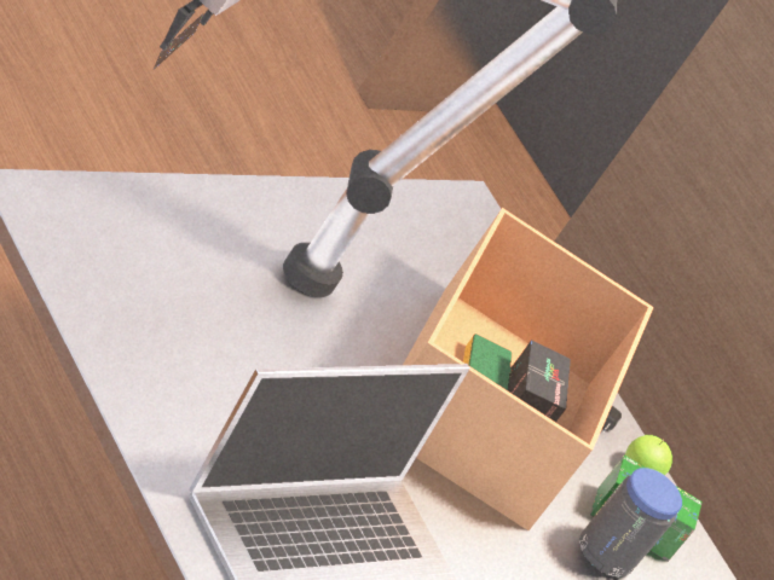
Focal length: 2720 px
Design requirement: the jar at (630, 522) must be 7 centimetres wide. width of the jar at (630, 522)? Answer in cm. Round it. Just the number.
8

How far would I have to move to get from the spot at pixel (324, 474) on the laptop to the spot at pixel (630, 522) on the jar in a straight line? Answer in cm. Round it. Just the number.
43

